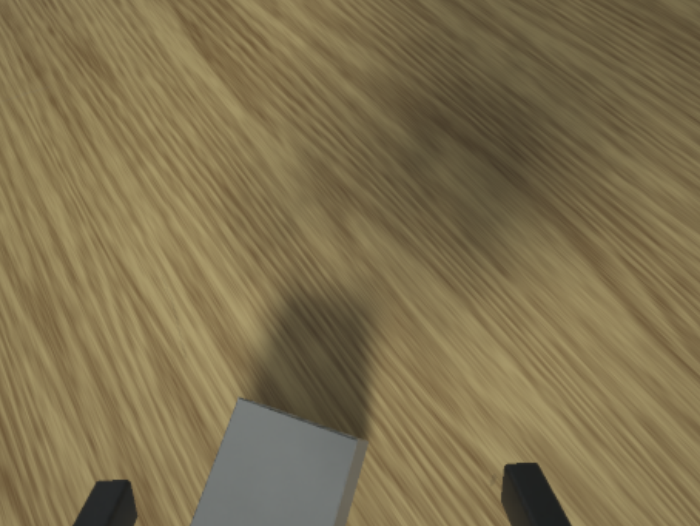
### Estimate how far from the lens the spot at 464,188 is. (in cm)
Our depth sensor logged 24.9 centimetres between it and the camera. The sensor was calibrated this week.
24.9

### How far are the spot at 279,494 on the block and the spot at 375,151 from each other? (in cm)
17.1

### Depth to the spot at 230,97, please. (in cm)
28.8

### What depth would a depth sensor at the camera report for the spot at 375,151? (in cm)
26.3

